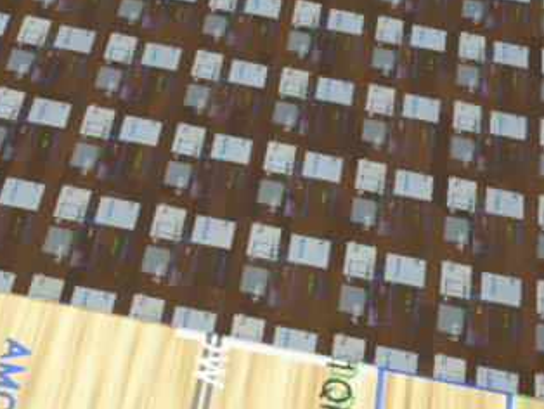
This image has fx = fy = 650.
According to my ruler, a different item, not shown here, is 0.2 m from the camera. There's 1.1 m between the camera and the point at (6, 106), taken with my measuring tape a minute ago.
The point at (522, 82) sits 1.25 m from the camera.
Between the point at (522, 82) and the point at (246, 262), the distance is 0.62 m.
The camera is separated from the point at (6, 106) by 1.1 m.
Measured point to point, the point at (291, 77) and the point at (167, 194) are 0.32 m apart.
